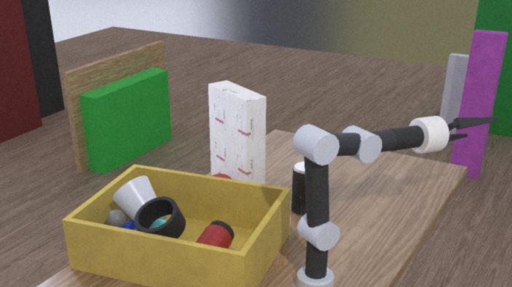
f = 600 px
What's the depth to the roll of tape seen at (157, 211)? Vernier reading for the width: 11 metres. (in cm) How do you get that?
11 metres can't be right, so I'll go by the picture.
Actual size ≈ 10.2 cm
Edges: (137, 211), (185, 220)
Size in pixels = √((185 - 137)² + (220 - 211)²) = 49 px
Distance from the camera = focal length × actual size / size in pixels = 600 × 10.2 / 49 = 124.9 cm
